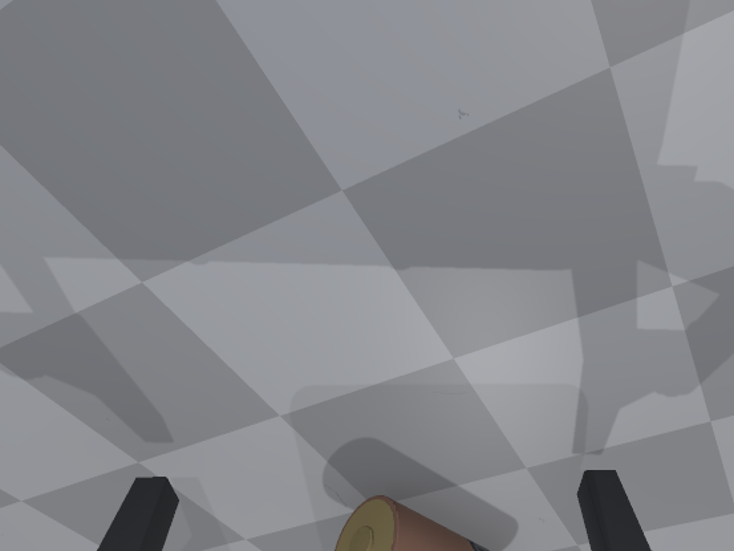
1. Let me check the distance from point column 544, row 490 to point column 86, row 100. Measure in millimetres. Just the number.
135
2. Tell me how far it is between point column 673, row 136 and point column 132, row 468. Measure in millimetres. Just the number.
147
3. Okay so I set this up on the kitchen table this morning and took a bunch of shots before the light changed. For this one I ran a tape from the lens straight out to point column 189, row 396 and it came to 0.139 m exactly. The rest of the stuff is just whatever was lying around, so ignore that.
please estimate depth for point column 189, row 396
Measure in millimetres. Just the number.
139
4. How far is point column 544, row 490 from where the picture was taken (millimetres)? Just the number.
153
